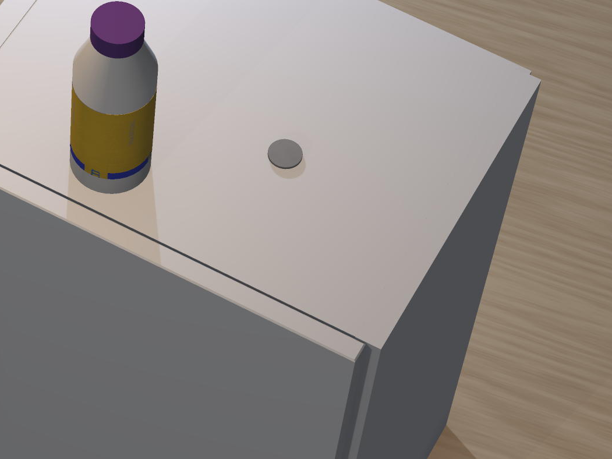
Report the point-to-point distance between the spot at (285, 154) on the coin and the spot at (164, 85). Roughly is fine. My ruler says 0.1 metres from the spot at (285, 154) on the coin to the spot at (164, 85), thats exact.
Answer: 0.1 metres
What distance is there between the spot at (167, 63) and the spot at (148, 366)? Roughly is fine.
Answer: About 0.2 metres
